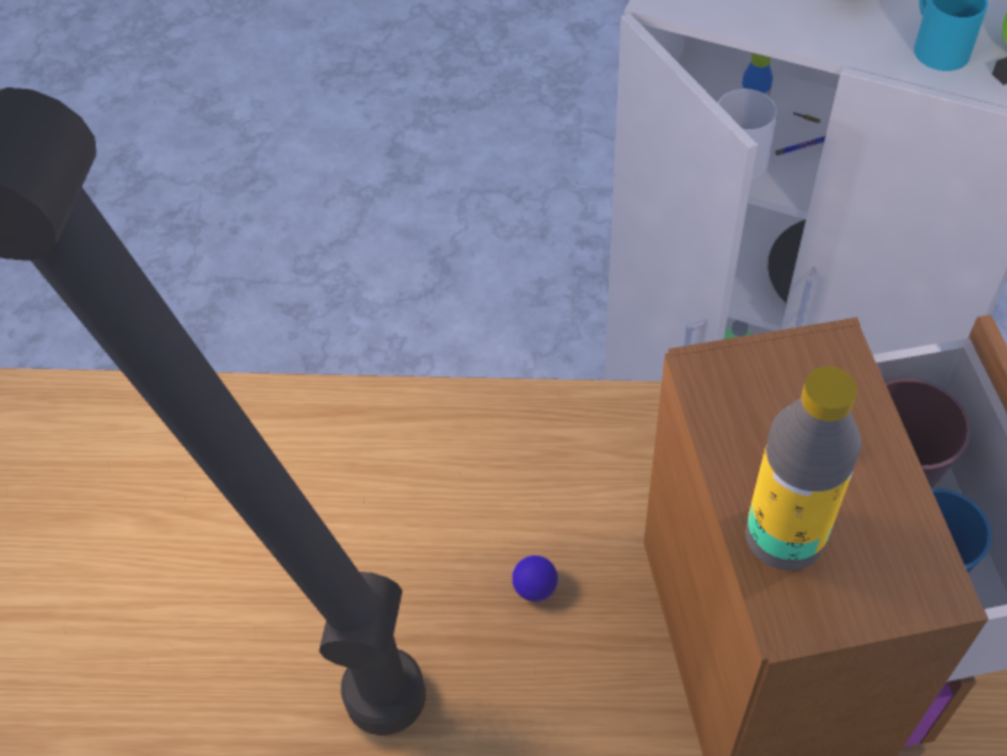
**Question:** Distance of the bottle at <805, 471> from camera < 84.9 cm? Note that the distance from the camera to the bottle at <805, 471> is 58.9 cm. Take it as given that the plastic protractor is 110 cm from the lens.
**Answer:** Yes

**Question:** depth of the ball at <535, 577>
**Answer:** 89.6 cm from the camera.

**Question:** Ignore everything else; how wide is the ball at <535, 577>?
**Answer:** 3.3 cm wide.

